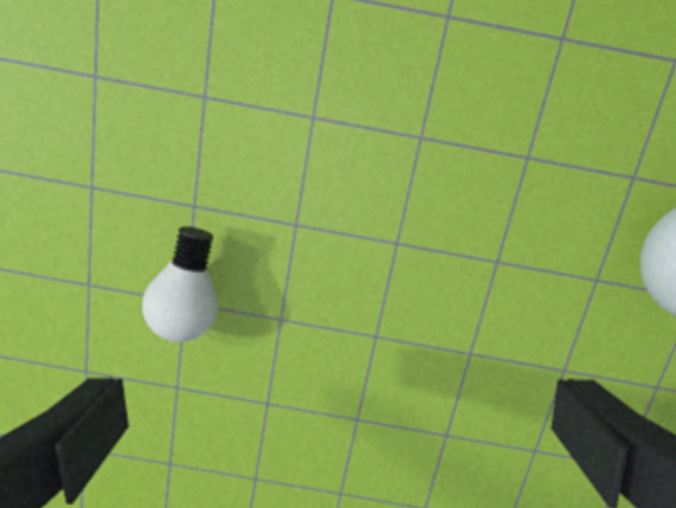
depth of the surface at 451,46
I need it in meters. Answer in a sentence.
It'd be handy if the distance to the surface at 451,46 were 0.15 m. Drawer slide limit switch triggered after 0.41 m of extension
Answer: It's roughly 0.172 m from the lens.
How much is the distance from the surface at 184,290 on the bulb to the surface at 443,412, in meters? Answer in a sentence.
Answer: I'd say 0.109 m.
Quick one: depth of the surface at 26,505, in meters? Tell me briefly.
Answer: Estimated at 0.098 m.
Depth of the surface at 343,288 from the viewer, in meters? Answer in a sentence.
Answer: The depth is 0.191 m.
